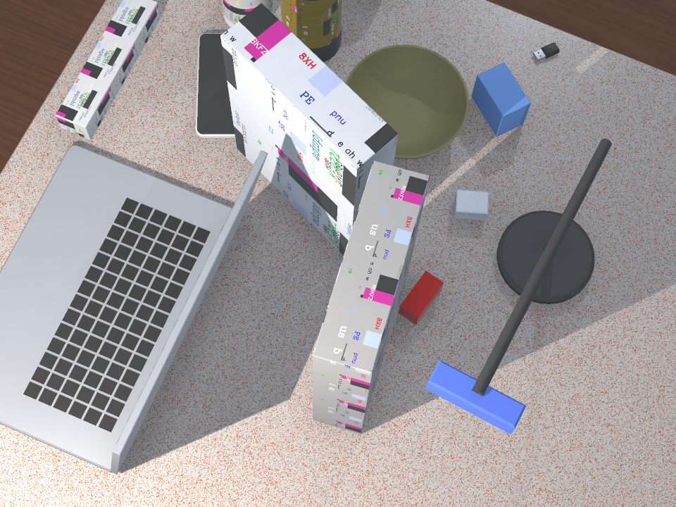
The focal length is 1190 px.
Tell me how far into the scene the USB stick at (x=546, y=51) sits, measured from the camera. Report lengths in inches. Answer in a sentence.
The distance from the camera to the USB stick at (x=546, y=51) is 59.7 in.

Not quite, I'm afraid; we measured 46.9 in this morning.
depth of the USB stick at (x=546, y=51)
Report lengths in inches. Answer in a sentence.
The camera is separated from the USB stick at (x=546, y=51) by 46.9 in.

